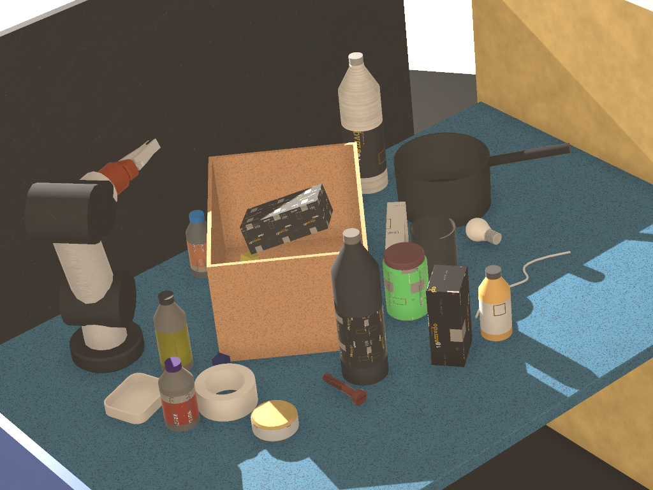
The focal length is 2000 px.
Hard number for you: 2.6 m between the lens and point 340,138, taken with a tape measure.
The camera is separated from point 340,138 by 2.6 m.
